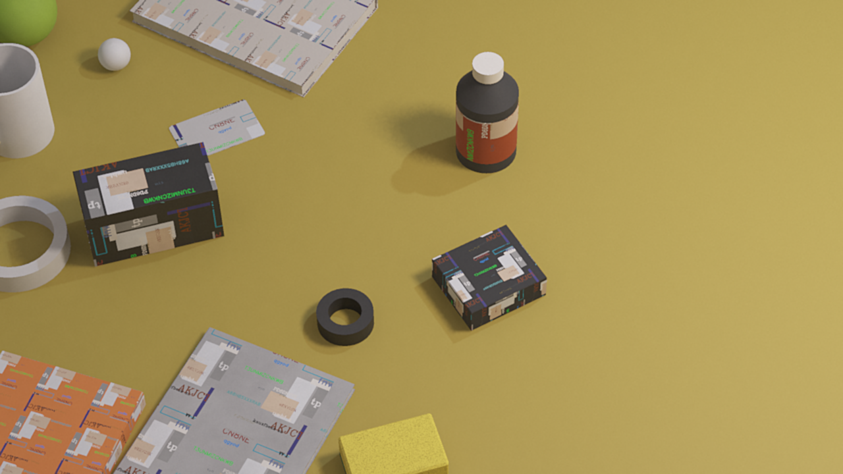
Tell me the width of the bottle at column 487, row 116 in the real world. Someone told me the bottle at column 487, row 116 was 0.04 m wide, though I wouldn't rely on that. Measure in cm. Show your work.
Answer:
Depth ≈ 194.1 cm
Opposite edges: (456, 112), (517, 112)
Apparent size = 517 − 456 = 61 px
Focal length ≈ 1970 px
Real size = depth × apparent size / focal length = 194.1 × 61 / 1970 = 6.0 cm
